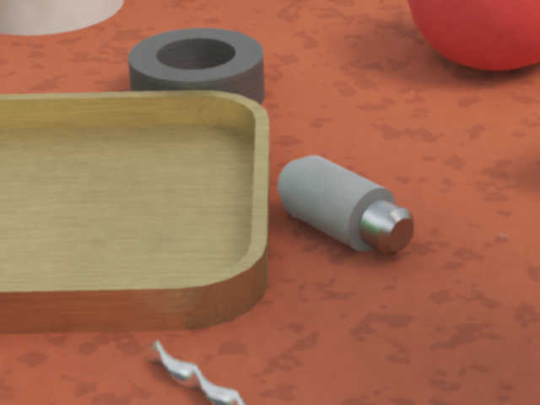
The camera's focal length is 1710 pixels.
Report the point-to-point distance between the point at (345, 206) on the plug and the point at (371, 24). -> 20.4 cm
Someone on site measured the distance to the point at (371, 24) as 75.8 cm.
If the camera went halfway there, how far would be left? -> 37.9 cm
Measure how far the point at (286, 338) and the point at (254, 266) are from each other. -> 2.7 cm
